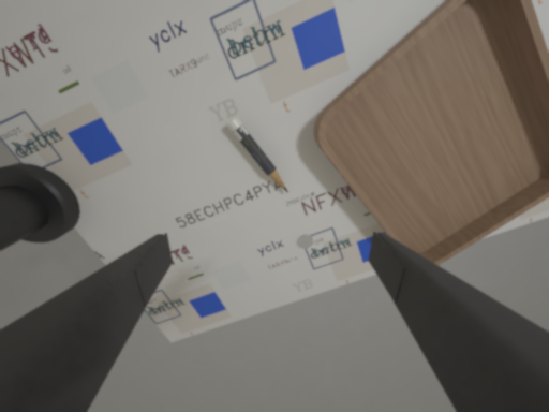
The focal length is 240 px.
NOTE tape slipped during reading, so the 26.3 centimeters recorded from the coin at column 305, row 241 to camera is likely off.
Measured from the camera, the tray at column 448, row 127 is 25.7 centimeters away.
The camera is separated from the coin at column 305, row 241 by 30.8 centimeters.
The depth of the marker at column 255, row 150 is 24.9 centimeters.
